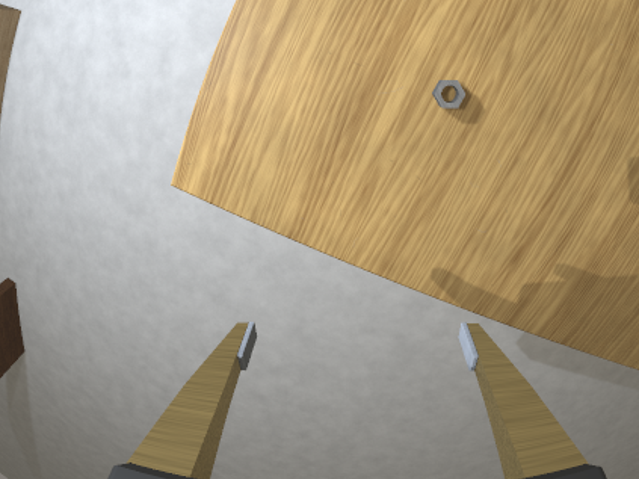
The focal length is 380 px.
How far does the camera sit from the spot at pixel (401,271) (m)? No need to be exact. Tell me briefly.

Approximately 0.31 meters.

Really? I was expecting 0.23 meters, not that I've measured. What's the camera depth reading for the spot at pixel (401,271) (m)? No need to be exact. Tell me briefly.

0.31 meters.

